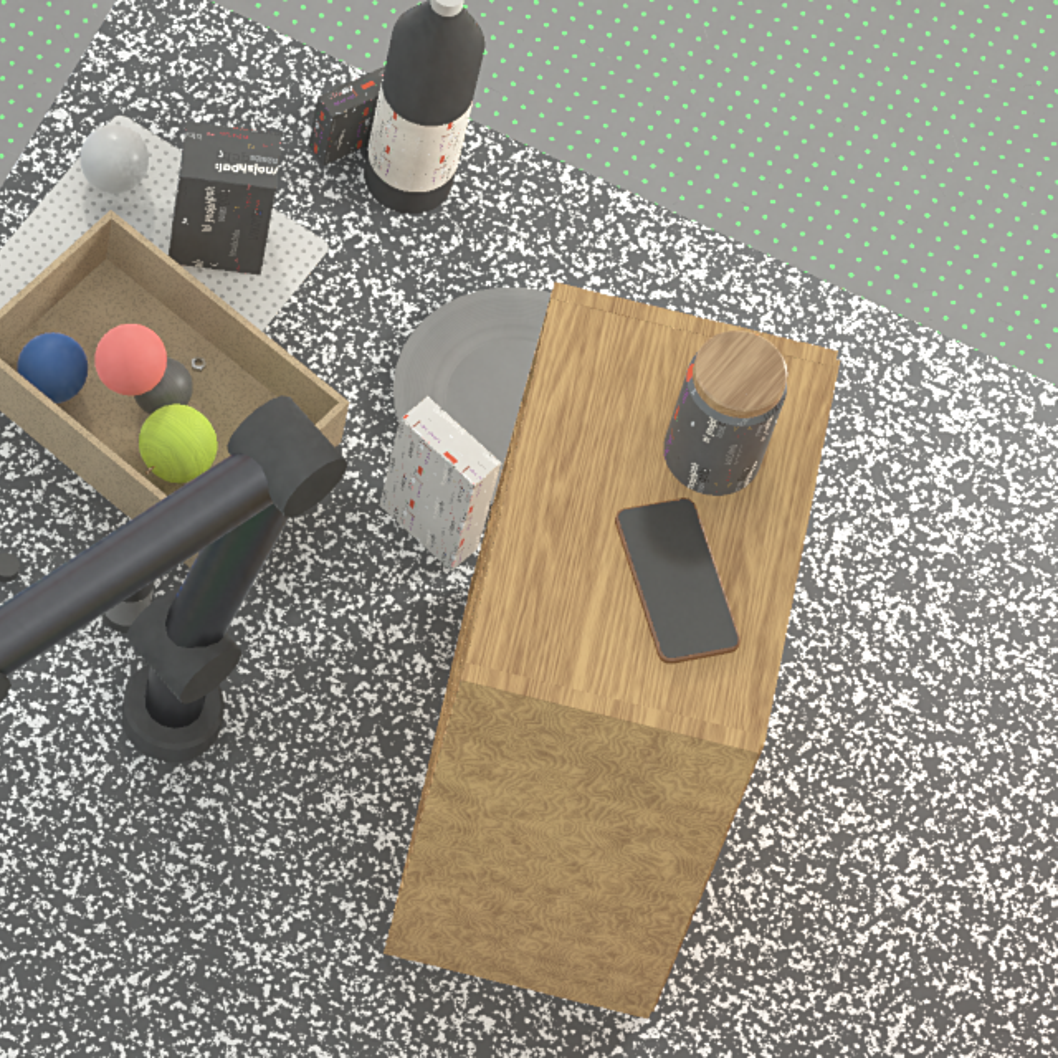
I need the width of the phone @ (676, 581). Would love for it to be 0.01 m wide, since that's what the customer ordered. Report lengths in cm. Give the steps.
Distance from the camera ~ 398.0 cm
Opposite edges: (639, 593), (716, 567)
Apparent size = sqrt((716 - 639)**2 + (593 - 567)**2) = 81 px
Focal length ~ 4930 px
True size = distance from the camera * apparent size / focal length = 398.0 * 81 / 4930 = 6.5 cm
